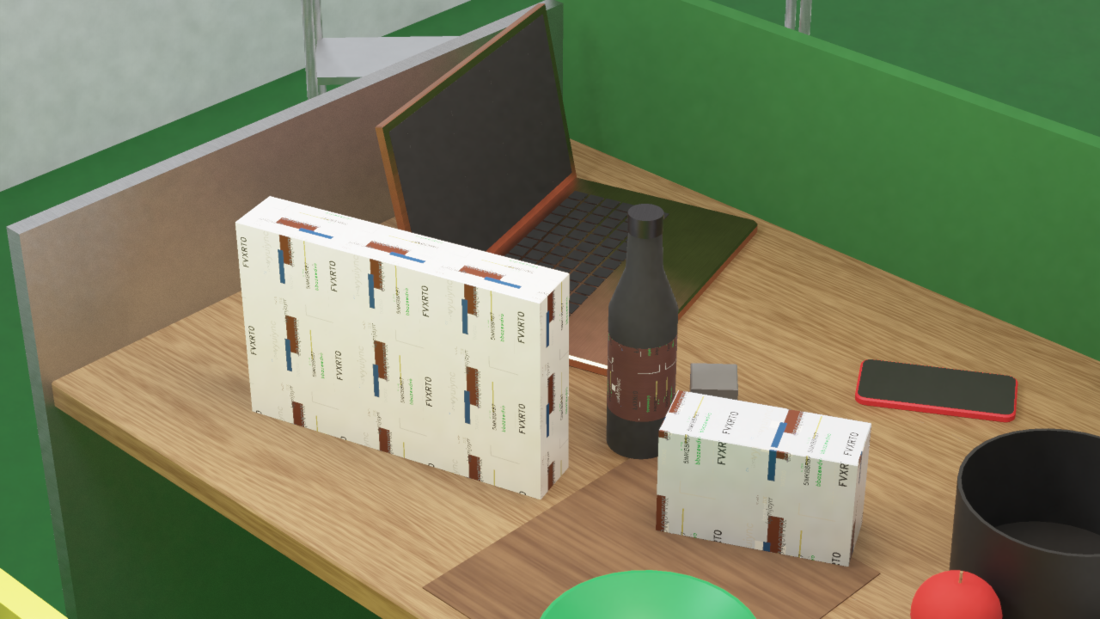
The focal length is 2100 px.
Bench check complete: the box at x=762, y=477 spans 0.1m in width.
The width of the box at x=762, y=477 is 0.1m.
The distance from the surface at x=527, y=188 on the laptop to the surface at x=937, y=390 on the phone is 0.4m.
